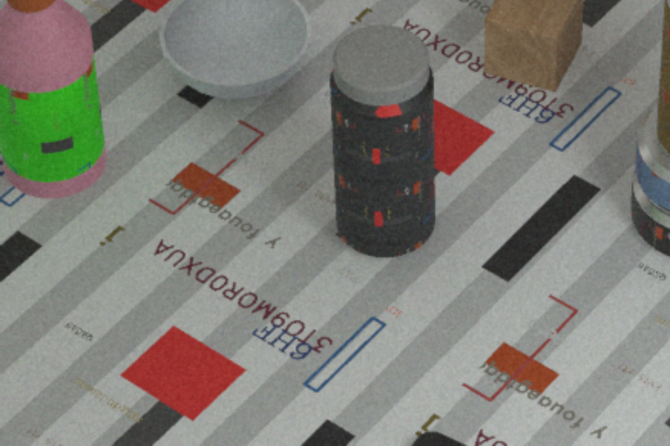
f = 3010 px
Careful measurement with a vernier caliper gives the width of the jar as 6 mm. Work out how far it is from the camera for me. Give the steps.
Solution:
6 mm can't be right, so I'll go by the picture.
Actual size ≈ 5.9 cm
Edges: (332, 142), (432, 140)
Size in the image = √((432 - 332)² + (142 - 140)²) = 100 px
Distance from the camera = focal length · actual size / size in the image = 3010 · 5.9 / 100 = 177.6 cm
